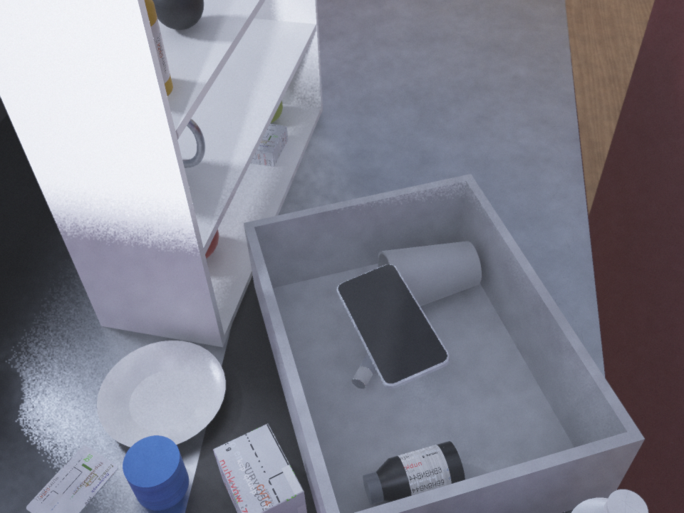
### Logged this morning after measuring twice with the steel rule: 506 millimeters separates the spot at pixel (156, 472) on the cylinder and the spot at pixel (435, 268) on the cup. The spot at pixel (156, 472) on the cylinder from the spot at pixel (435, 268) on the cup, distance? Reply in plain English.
Going straight from the spot at pixel (156, 472) on the cylinder to the spot at pixel (435, 268) on the cup covers 506 millimeters.

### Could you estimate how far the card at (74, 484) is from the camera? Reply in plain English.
The camera sees the card at (74, 484) at a depth of 985 millimeters.

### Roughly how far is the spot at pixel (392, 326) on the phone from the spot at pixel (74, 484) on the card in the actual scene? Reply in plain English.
A straight line from the spot at pixel (392, 326) on the phone to the spot at pixel (74, 484) on the card would be 492 millimeters long.

